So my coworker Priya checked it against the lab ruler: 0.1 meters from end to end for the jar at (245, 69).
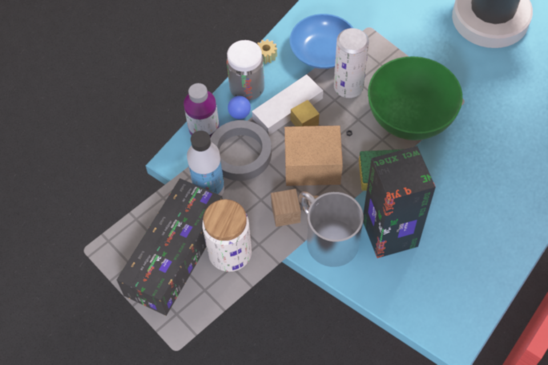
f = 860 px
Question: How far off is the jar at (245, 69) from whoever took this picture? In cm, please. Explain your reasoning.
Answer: True size ~ 10.0 cm (from the question)
Opposite edges: (244, 40), (246, 98)
Size in the image = sqrt((246 - 244)**2 + (98 - 40)**2) = 58 px
Distance = focal length * true size / size in the image = 860 * 10.0 / 58 = 148.3 cm
